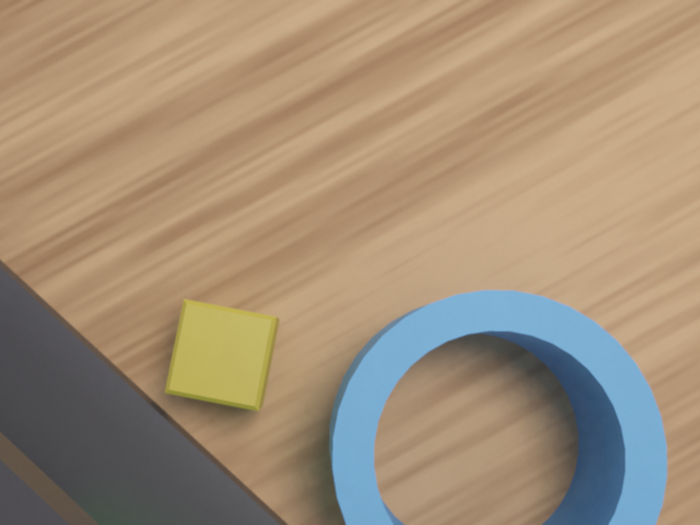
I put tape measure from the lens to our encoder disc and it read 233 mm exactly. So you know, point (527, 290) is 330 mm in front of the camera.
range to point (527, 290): 330 mm
